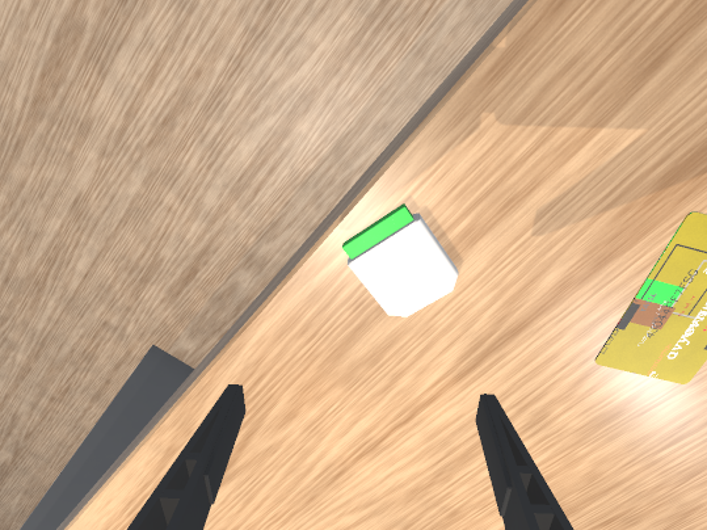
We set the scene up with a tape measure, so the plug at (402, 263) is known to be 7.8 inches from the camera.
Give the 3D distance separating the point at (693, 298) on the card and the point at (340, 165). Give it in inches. About 29.1 inches.
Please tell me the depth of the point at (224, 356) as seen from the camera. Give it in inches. About 9.4 inches.
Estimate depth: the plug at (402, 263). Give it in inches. 7.8 inches.
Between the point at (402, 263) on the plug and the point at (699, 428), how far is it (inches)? About 8 inches.
